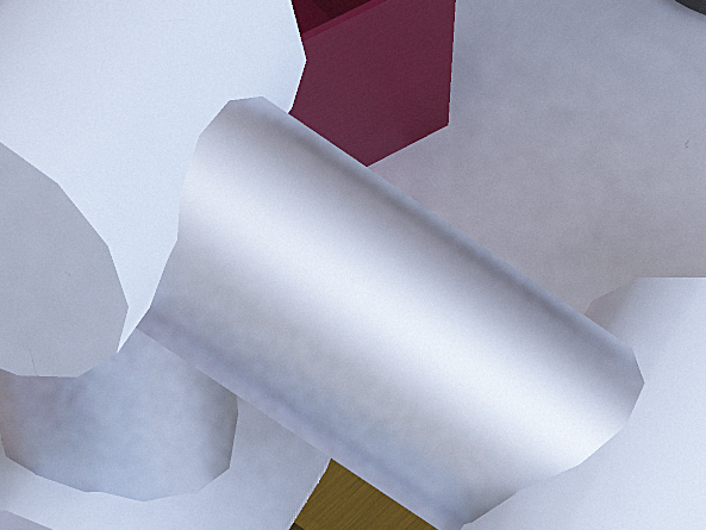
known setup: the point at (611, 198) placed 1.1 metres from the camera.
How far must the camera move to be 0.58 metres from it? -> 0.52 metres
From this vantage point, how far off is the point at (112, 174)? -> 0.689 metres
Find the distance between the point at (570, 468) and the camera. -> 0.727 metres
